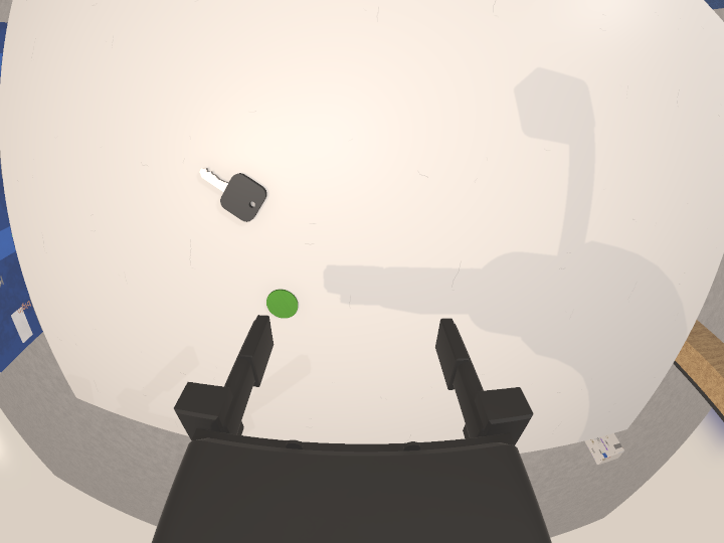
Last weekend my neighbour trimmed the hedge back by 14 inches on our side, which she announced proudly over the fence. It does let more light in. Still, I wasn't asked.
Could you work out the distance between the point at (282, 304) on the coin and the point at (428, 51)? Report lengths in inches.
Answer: 7.3 inches.
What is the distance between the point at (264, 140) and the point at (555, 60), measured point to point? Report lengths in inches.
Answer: 7.4 inches.
